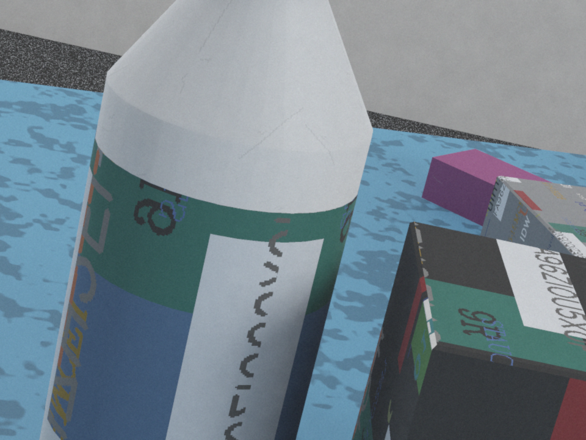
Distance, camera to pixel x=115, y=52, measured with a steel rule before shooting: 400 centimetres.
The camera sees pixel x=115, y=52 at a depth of 400 centimetres.
